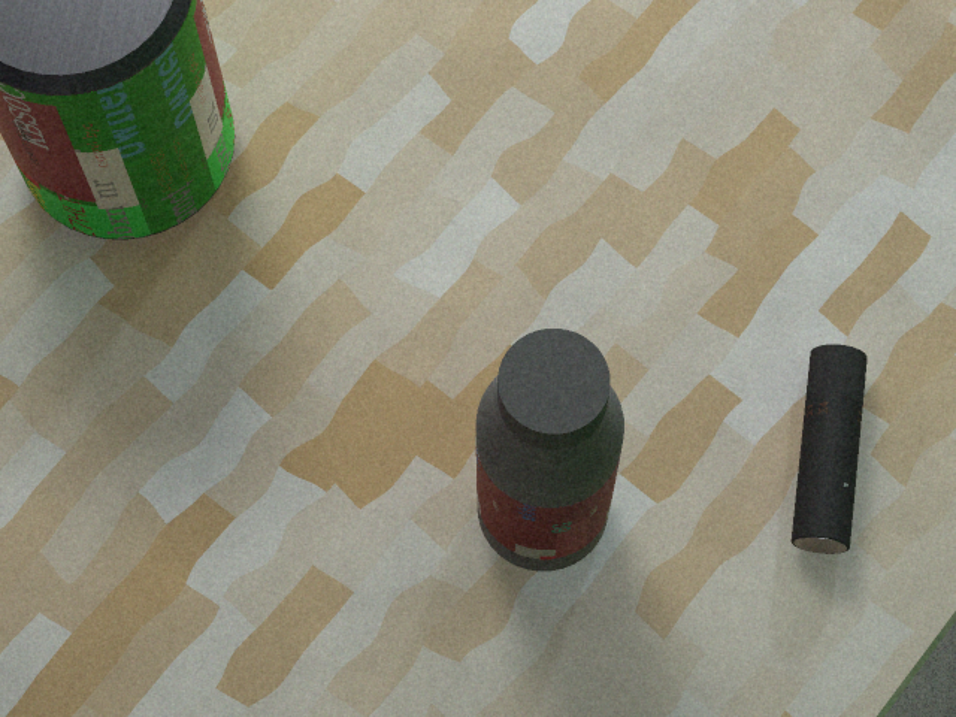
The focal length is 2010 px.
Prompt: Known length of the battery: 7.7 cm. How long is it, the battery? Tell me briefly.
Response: It's 7.7 cm long.

